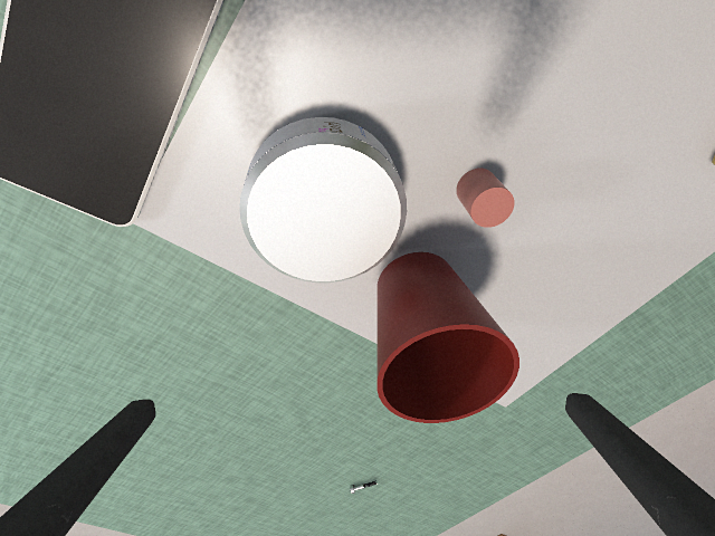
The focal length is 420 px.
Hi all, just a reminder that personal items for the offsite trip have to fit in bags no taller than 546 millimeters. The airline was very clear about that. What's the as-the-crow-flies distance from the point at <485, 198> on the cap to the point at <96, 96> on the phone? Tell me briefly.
Straight line: 195 millimeters.
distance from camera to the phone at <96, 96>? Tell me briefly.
Looks like 194 millimeters.
